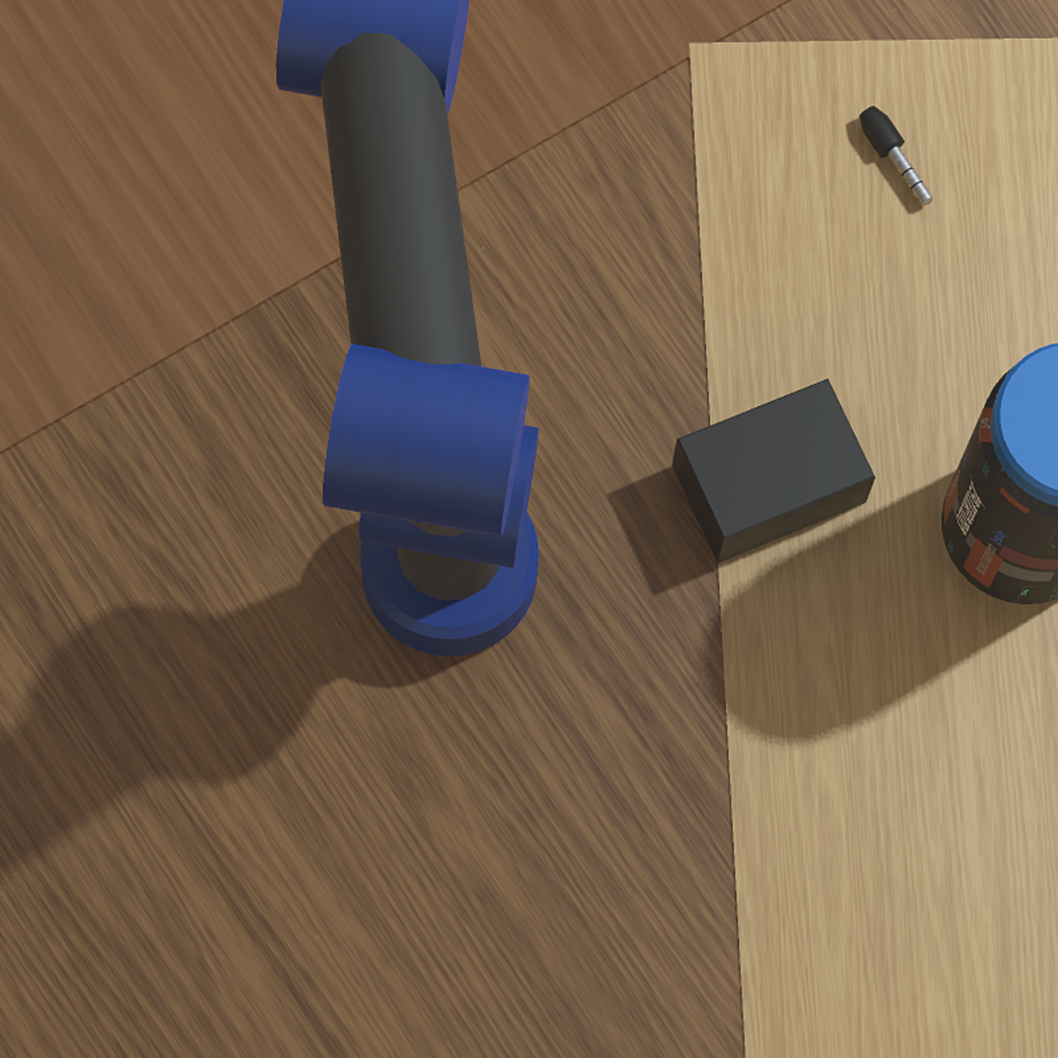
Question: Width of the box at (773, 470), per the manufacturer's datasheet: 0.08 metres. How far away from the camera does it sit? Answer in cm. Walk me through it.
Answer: Physical size ~ 8.0 cm (your figure)
Edge pixels: (691, 503), (854, 436)
Size in the image = sqrt((854 - 691)**2 + (503 - 436)**2) = 176 px
Focal length ~ 3540 px
Depth = focal length * physical size / size in the image = 3540 * 8.0 / 176 = 160.9 cm
